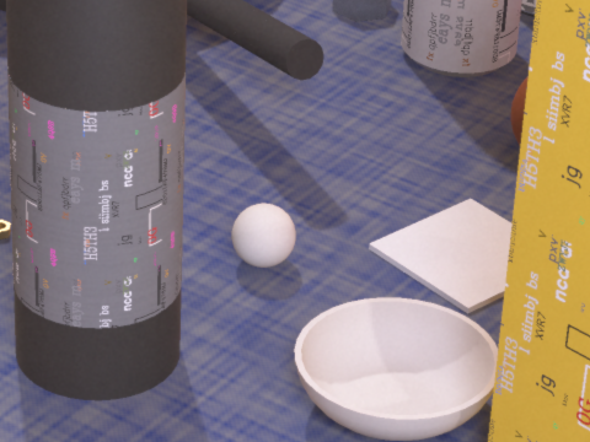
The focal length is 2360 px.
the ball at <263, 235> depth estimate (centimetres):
114
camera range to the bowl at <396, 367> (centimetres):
108
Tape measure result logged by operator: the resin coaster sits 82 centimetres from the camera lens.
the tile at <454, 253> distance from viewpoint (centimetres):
117
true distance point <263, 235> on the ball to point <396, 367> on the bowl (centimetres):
10
